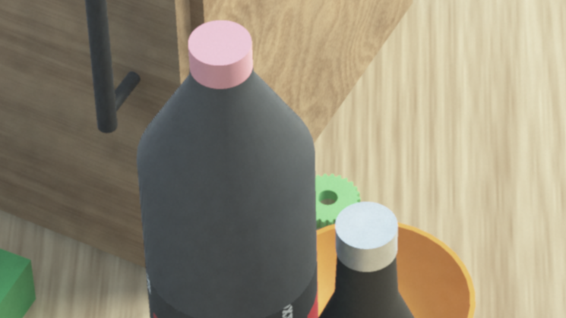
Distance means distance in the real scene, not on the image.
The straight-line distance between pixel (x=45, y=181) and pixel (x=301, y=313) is 25 centimeters.
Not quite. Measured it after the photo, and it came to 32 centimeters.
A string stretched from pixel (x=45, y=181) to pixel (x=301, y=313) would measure 32 centimeters.
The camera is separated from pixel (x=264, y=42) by 208 centimeters.
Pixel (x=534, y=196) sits 222 centimeters from the camera.
